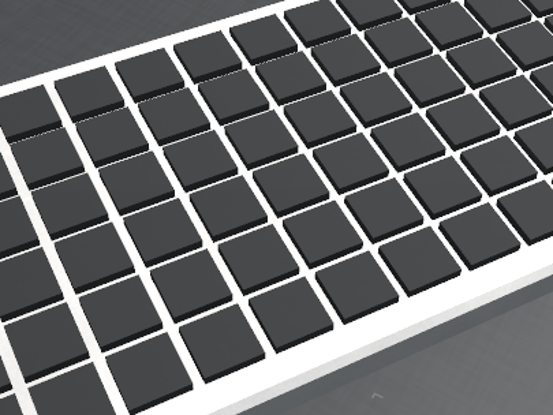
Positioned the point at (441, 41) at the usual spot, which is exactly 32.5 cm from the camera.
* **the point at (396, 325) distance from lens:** 26.3 cm.
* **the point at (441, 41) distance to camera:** 32.5 cm.
